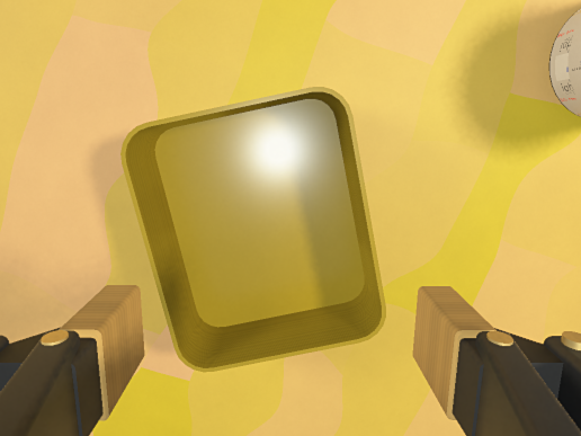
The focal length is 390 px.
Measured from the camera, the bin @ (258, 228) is 25.9 cm away.
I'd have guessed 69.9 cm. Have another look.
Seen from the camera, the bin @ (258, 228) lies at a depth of 25.9 cm.
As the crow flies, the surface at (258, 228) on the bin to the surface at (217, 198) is 3.3 cm.
